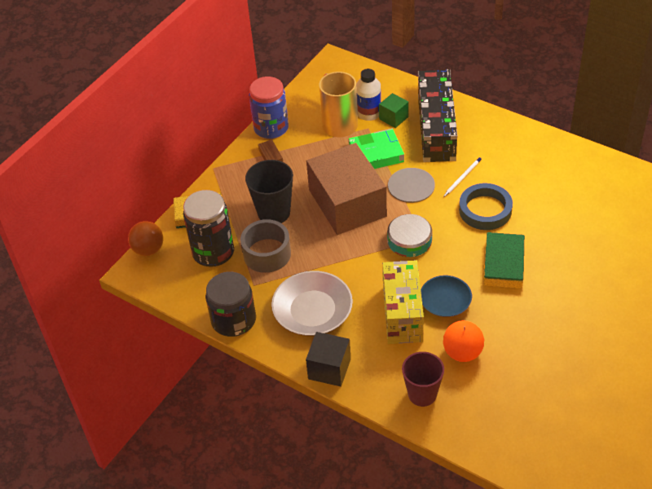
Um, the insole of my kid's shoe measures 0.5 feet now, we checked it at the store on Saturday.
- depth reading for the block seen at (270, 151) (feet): 7.4
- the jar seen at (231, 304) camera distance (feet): 6.2
